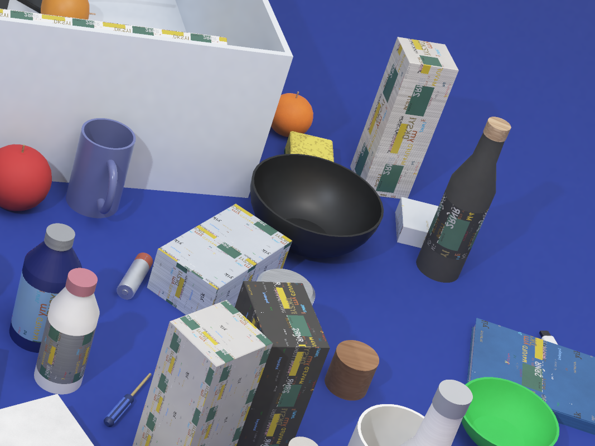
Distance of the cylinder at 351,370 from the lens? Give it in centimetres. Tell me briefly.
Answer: The camera is separated from the cylinder at 351,370 by 157 cm.
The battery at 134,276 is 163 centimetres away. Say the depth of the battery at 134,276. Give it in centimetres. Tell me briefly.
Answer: Along the camera's viewing axis, the battery at 134,276 is 163 cm out.
